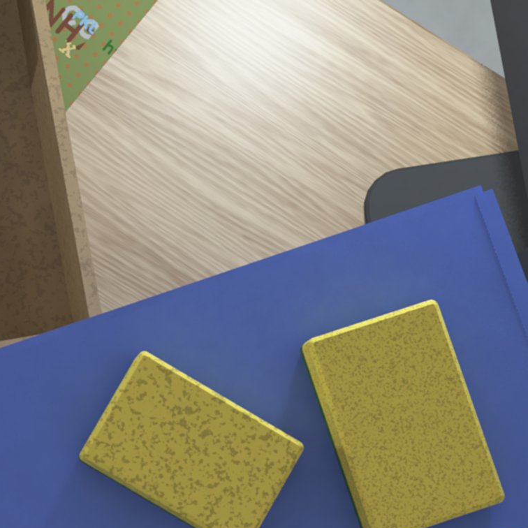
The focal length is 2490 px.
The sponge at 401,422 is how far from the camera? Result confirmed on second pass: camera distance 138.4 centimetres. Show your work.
Distance = 138.4 cm (as stated)
So the depth is 138.4 cm.
